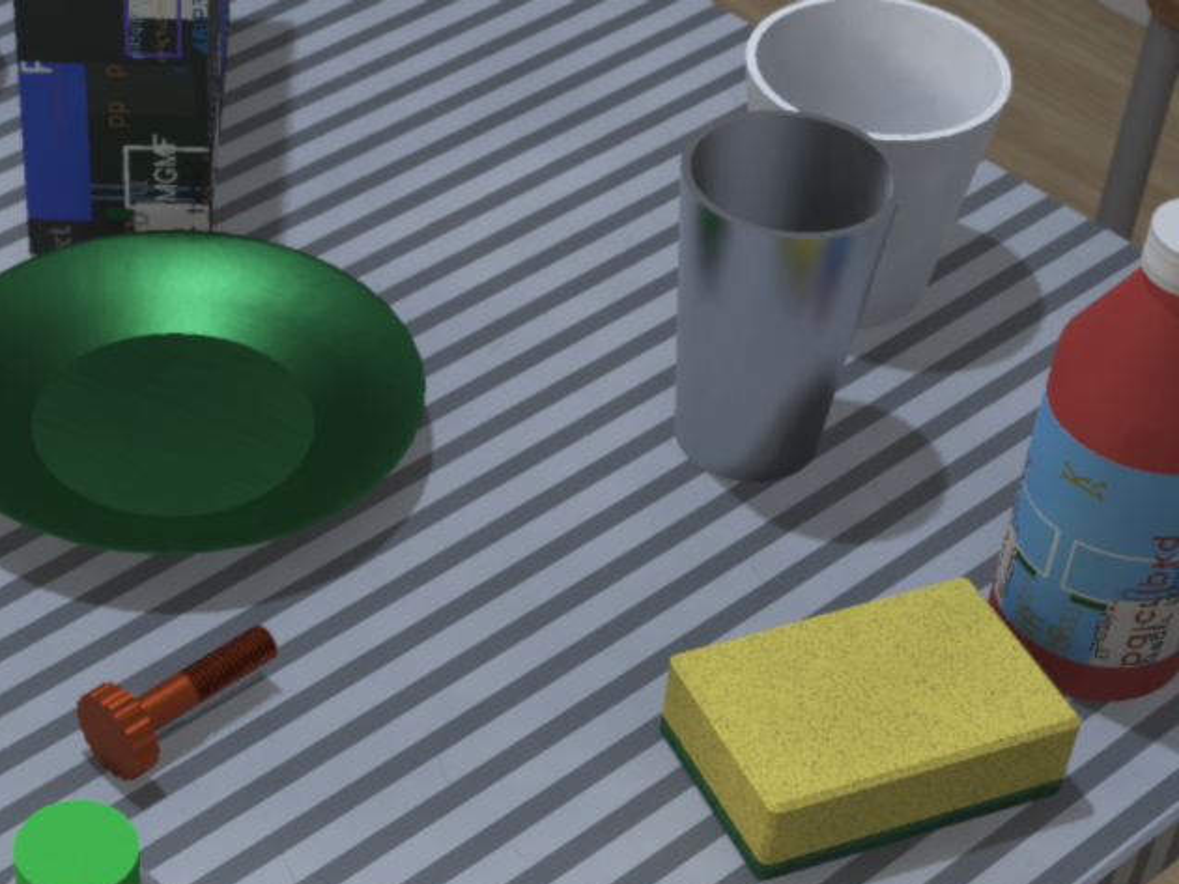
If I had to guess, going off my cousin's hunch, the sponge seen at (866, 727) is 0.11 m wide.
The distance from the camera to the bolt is 0.778 m.
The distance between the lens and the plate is 0.917 m.
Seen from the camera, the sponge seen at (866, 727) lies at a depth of 0.77 m.
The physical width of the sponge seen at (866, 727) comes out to 0.07 m.
